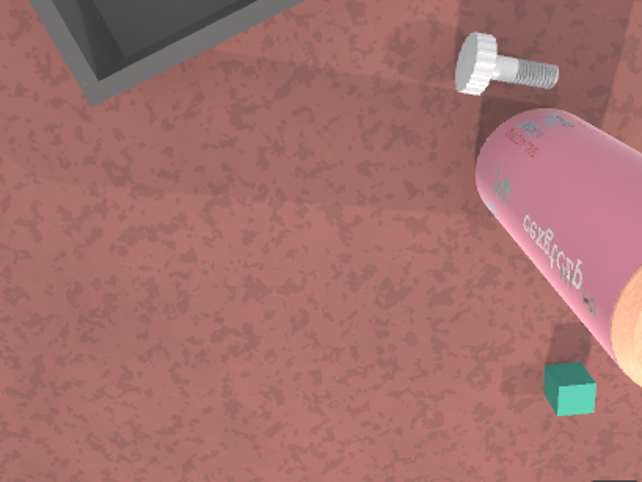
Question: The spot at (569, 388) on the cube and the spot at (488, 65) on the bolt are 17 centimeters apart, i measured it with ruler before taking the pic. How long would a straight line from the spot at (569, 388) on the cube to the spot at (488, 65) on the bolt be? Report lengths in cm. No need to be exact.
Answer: 17

